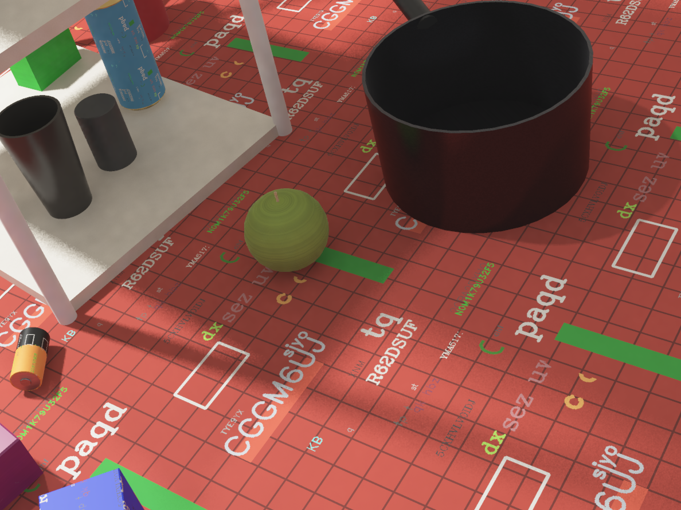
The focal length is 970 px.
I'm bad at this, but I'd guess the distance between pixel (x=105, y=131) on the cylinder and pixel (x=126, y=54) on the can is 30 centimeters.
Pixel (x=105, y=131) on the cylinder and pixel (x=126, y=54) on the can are 10 centimeters apart.
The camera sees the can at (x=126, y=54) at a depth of 102 centimeters.
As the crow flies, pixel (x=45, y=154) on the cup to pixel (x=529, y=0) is 57 centimeters.
